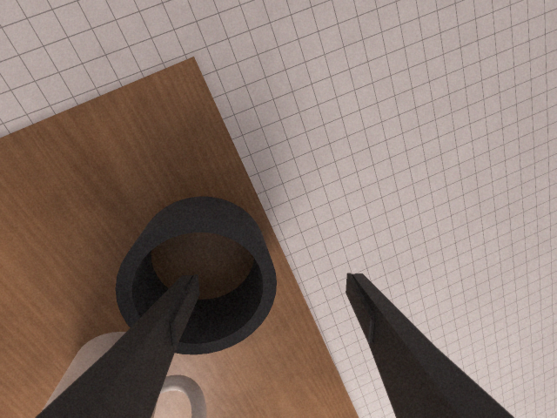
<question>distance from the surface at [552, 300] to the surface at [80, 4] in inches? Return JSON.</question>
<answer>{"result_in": 19.1}</answer>
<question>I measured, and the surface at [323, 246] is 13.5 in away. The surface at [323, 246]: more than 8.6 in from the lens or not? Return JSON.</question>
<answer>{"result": true}</answer>
